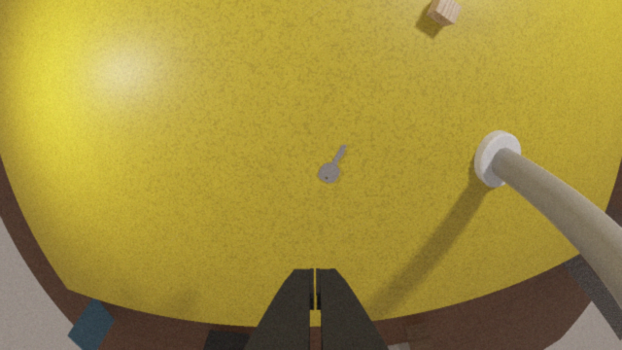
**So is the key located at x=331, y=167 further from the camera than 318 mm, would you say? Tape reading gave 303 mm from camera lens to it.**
No.

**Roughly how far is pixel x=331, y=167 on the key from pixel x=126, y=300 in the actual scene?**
Approx. 629 mm.

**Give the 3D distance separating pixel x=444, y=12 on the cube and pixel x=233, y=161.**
Approx. 308 mm.

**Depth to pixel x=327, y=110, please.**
Approx. 278 mm.

